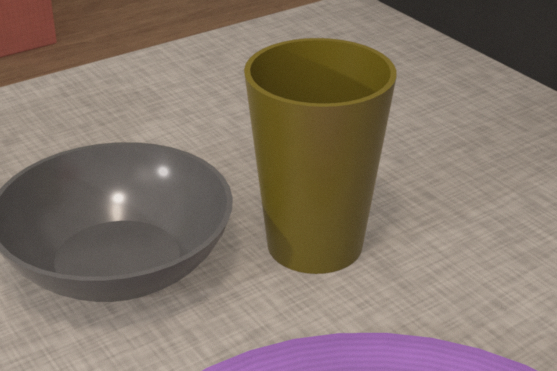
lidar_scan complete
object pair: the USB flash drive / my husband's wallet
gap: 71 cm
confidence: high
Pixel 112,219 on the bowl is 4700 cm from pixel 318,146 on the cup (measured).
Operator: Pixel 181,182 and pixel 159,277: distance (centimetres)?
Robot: 9.6 cm
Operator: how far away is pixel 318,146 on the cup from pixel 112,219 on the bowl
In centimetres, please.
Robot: Roughly 14.8 cm. The 4700 cm figure must have the wrong number or unit.
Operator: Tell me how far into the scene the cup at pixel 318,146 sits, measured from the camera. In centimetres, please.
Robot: 45.9 cm
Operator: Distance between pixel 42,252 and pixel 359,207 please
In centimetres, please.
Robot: 17.1 cm
